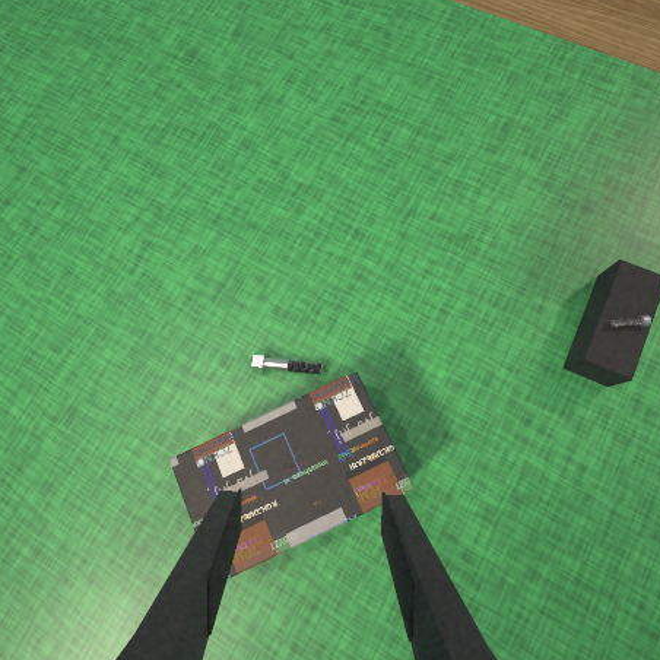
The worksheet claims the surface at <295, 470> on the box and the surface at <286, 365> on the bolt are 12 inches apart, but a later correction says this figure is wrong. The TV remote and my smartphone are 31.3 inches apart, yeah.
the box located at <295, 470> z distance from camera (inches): 10.1
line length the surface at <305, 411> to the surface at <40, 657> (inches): 8.5
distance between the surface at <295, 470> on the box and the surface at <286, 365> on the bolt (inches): 3
